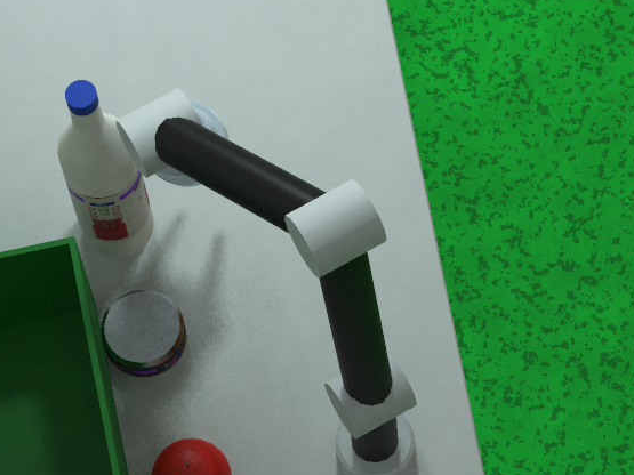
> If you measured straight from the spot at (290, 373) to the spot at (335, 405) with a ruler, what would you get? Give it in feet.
Close to 0.6 feet.
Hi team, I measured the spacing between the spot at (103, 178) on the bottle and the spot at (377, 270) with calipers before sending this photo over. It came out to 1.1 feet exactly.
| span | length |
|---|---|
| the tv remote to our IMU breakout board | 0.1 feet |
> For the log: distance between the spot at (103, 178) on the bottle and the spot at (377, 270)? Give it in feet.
Using the given value, 1.1 feet.
